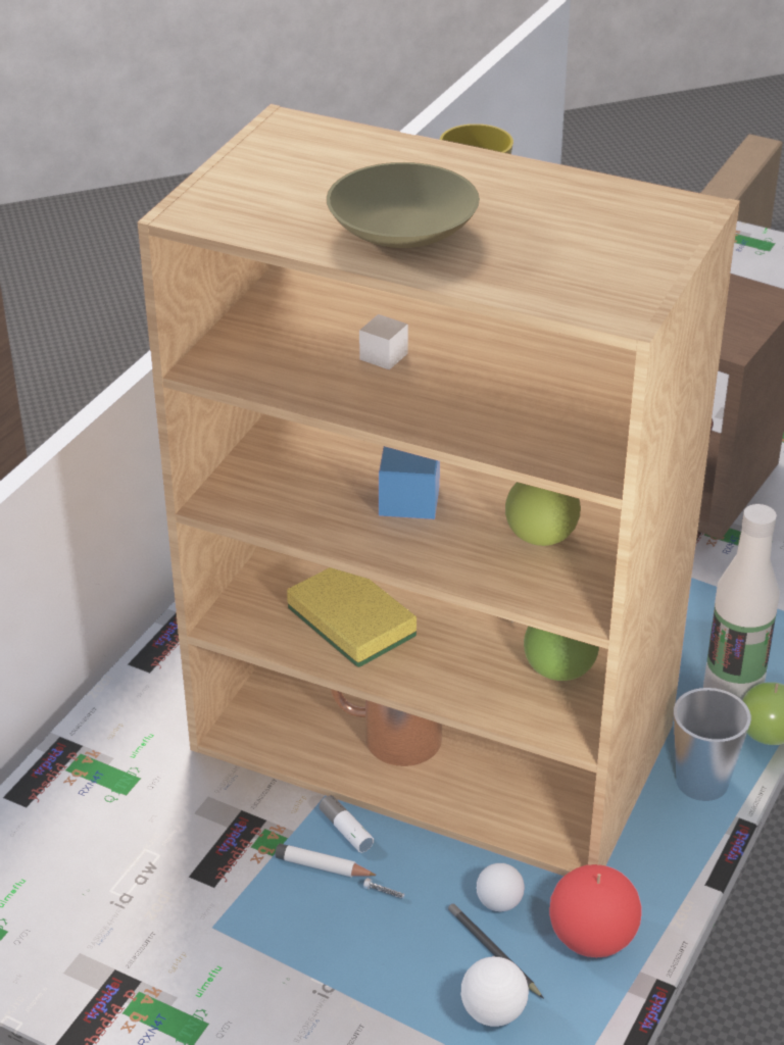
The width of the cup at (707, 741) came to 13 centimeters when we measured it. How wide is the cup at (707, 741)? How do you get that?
Actual size ≈ 13.0 cm (your figure)
There's nothing to calculate: the width is 13.0 cm.
